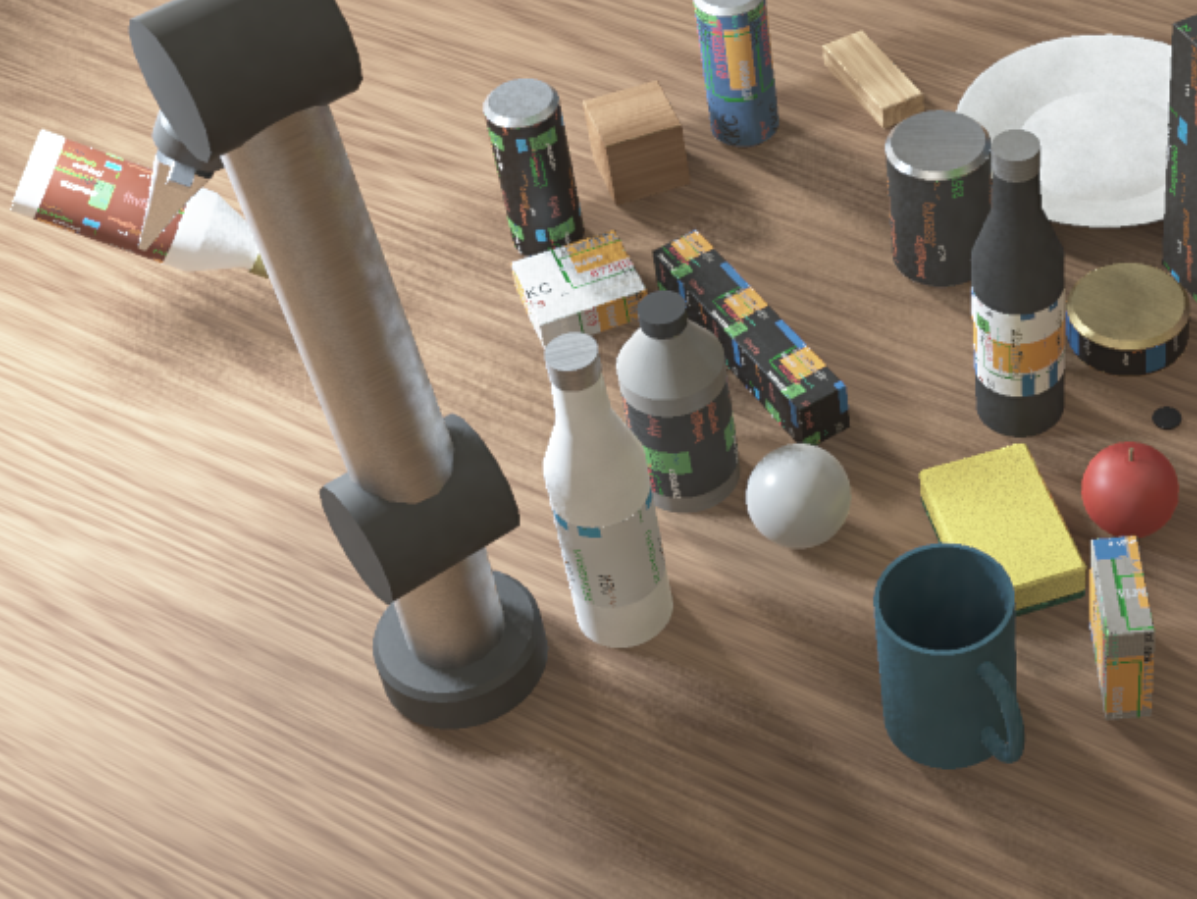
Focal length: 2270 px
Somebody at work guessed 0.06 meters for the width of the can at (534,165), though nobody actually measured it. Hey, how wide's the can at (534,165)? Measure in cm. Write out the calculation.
Distance: about 160.3 cm
Opposite edges: (499, 173), (570, 157)
Apparent span = sqrt((570 - 499)^2 + (173 - 157)^2) = 73 px
Physical span = distance * apparent span / focal length = 160.3 * 73 / 2270 = 5.2 cm
